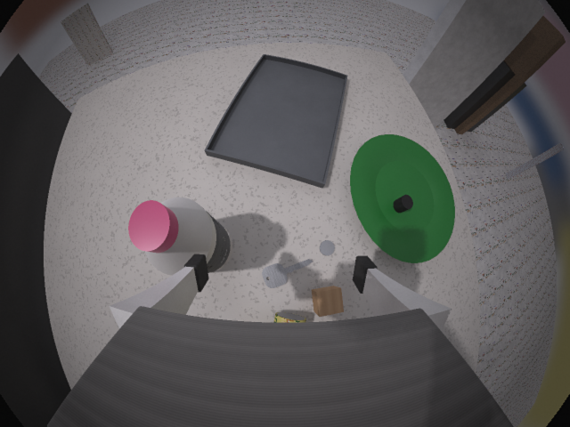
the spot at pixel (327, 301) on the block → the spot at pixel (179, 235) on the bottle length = 6.1 inches.
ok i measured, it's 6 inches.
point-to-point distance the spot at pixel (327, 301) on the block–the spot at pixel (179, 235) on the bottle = 6 inches.
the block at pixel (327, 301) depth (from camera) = 7.7 inches.
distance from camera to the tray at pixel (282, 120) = 10.7 inches.
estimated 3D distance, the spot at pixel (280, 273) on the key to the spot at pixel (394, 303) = 6.2 inches.
